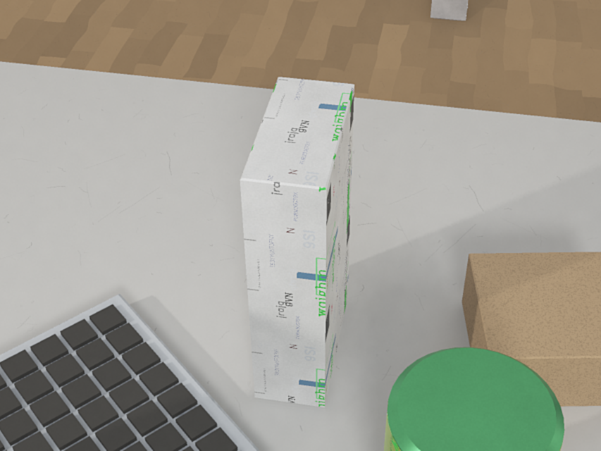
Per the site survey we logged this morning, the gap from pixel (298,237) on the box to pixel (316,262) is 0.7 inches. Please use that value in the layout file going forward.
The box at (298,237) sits 18.6 inches from the camera.
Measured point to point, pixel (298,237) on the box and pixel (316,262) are 0.7 inches apart.
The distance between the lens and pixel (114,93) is 31.5 inches.
